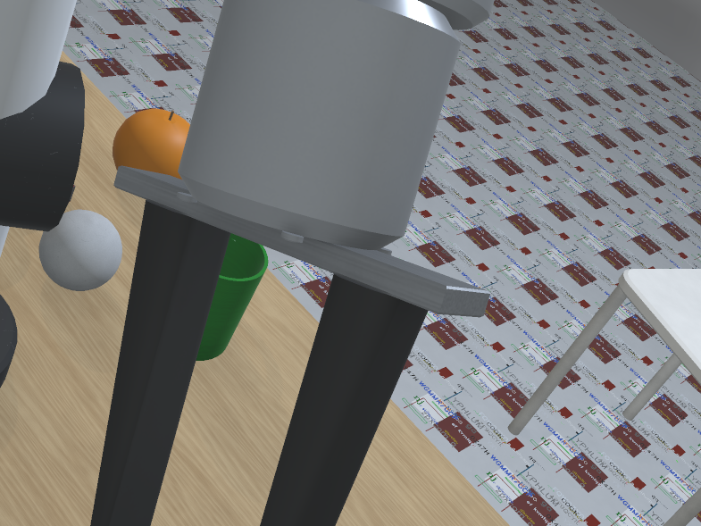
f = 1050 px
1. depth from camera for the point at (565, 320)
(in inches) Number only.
106.9
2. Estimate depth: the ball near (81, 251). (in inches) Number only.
32.2
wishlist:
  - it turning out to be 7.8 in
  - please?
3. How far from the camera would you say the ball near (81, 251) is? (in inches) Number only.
32.2
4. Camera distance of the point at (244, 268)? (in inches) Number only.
34.6
